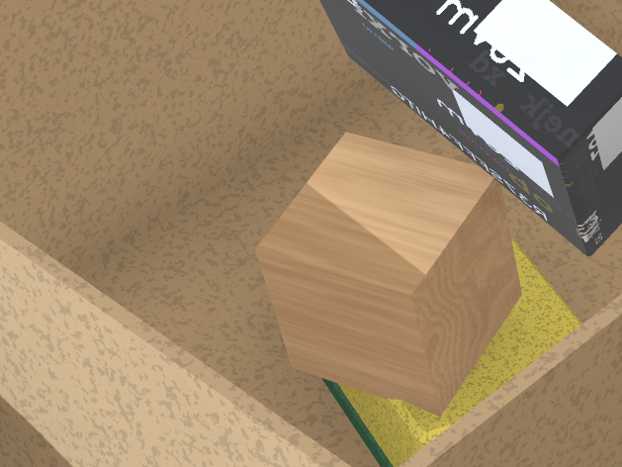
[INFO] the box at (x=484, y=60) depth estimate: 48.8 cm.
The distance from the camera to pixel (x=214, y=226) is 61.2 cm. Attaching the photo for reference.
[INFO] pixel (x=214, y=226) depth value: 61.2 cm.
